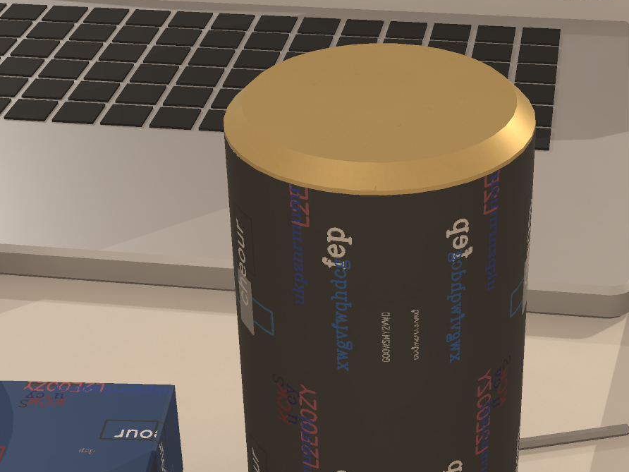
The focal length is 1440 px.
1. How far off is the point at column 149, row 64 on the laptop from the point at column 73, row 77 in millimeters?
about 31 millimetres
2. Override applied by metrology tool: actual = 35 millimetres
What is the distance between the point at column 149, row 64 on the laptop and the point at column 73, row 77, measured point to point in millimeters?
35 millimetres
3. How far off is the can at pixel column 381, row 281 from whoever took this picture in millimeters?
about 321 millimetres
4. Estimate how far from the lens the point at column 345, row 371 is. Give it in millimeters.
about 336 millimetres
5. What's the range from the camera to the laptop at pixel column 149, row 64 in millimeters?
about 659 millimetres
